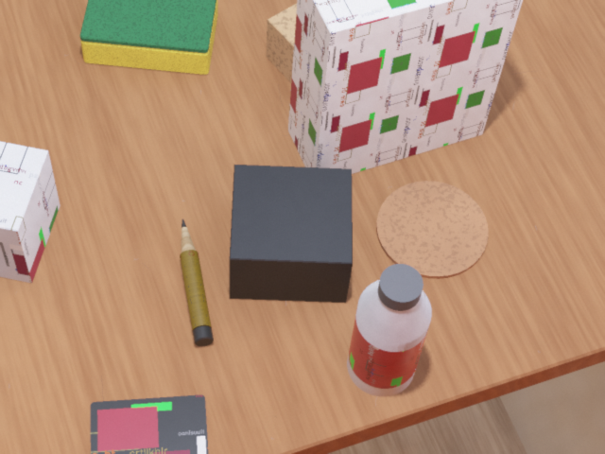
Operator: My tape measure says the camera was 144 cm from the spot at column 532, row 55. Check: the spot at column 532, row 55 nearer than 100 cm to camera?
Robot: No
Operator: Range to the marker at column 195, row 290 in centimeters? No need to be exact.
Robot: ~123 cm
